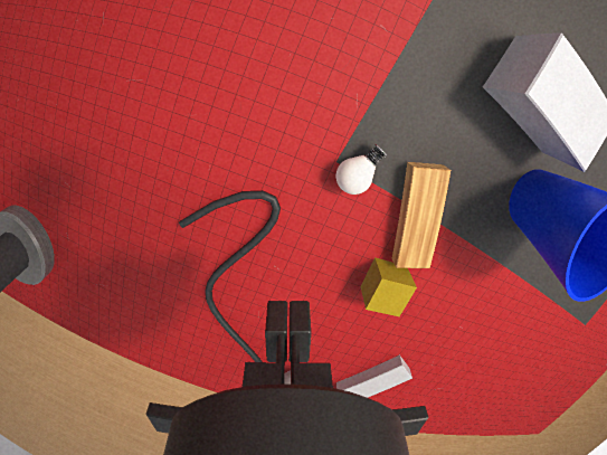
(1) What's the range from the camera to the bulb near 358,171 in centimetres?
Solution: 21.7
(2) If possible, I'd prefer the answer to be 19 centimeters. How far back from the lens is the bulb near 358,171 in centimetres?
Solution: 21.7
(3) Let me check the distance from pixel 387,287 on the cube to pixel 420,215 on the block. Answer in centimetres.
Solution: 6.2
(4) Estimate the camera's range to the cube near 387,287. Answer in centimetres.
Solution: 25
